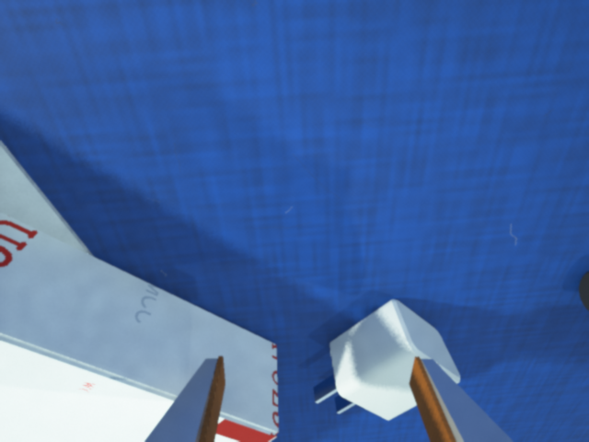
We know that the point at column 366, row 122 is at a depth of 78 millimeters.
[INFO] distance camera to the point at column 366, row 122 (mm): 78
